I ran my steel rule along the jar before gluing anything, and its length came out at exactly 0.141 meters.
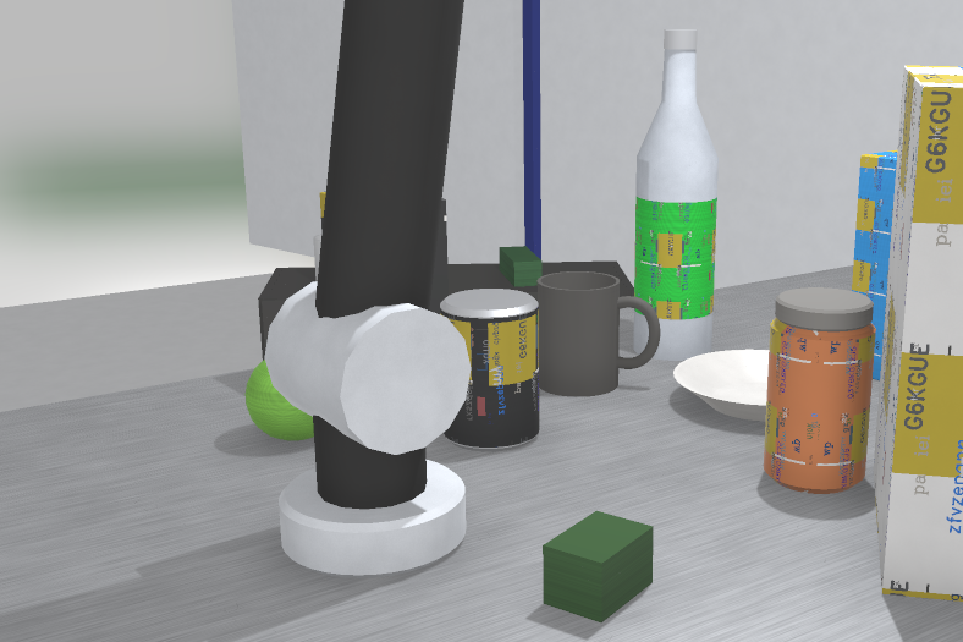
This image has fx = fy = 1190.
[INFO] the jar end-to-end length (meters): 0.141
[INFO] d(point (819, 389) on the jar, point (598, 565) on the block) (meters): 0.229
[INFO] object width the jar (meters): 0.069
